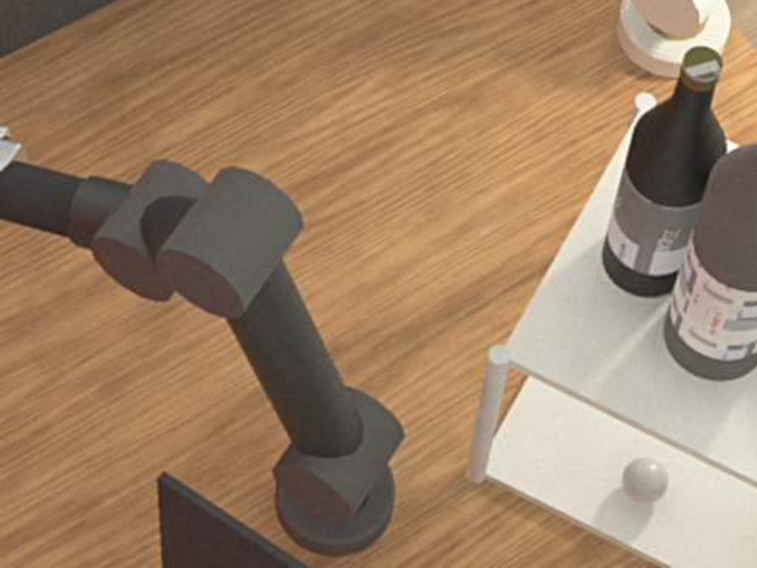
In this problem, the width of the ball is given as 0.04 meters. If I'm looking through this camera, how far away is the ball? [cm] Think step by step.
Real size = 4.0 cm (as stated)
Opposite edges: (623, 480), (667, 480)
Size in pixels = 667 - 623 = 44 px
Focal length: about 2550 px
Depth = focal length * real size / size in pixels = 2550 * 4.0 / 44 = 231.8 cm
